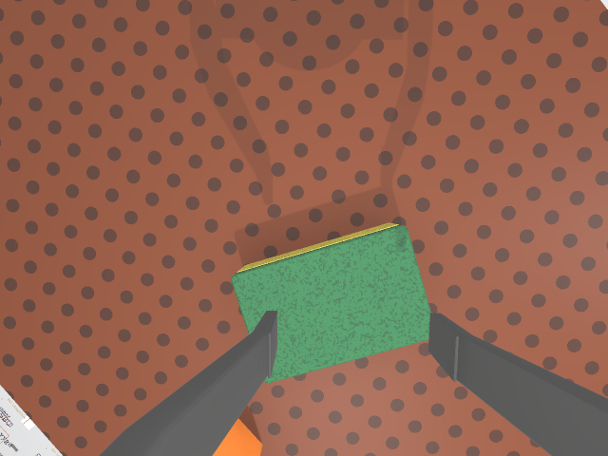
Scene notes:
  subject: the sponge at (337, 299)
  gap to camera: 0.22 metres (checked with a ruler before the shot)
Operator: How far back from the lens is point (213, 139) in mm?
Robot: 255 mm.
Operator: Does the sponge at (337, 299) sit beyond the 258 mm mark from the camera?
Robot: Nope.
